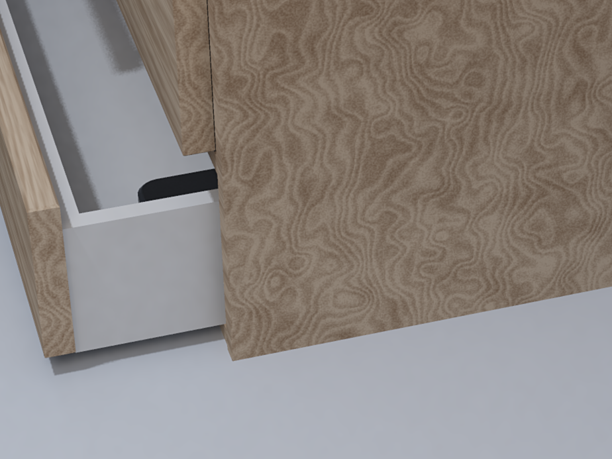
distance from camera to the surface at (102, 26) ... 1.005m.
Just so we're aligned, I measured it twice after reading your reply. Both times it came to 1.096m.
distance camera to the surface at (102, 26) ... 1.096m.
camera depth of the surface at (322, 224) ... 0.866m.
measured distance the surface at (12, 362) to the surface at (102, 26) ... 0.256m.
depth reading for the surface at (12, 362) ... 0.896m.
